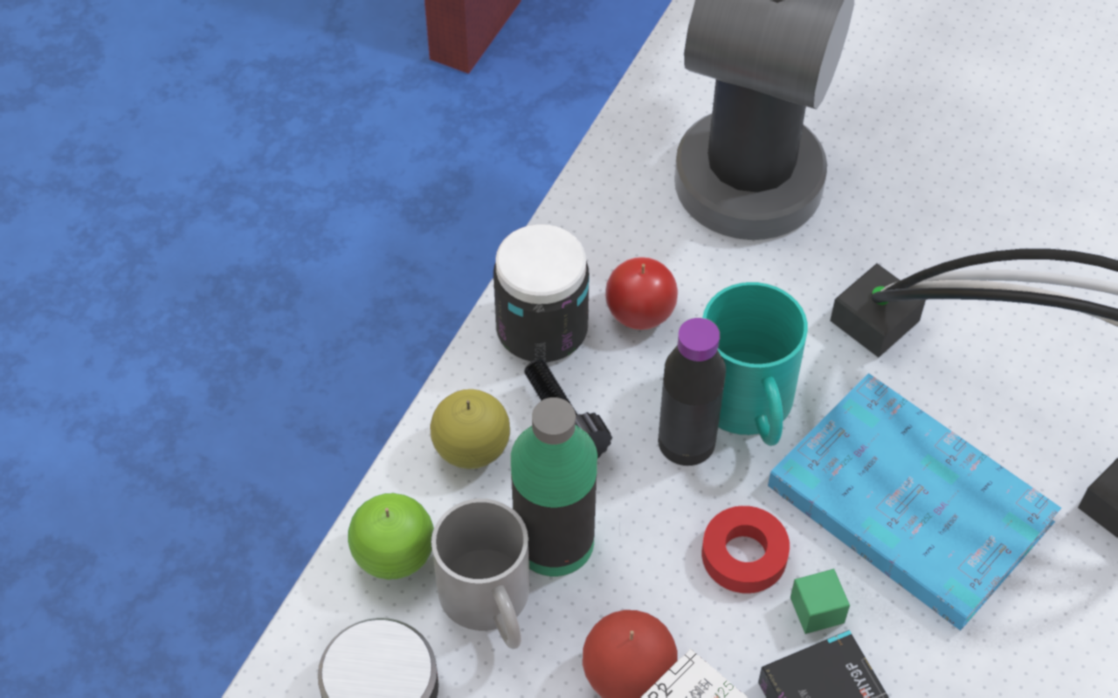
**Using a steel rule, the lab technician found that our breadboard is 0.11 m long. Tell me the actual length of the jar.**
0.11 m

